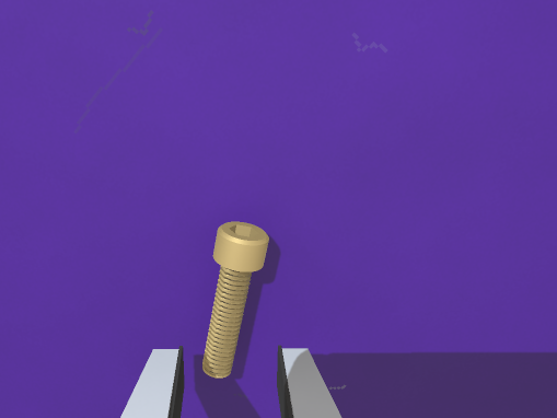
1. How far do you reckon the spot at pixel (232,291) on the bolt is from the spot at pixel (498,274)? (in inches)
Just about 2.7in.
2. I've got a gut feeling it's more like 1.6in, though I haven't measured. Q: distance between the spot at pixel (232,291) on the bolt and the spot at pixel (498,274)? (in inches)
I get 2.7in.
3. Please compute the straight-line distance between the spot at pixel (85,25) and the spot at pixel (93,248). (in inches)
approx 2.1in
